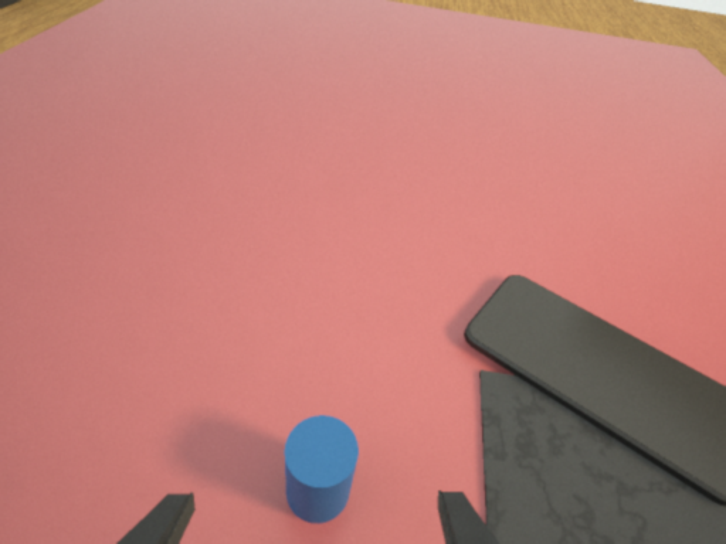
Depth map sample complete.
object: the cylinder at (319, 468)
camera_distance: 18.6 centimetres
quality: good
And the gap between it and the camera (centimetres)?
18.6 centimetres
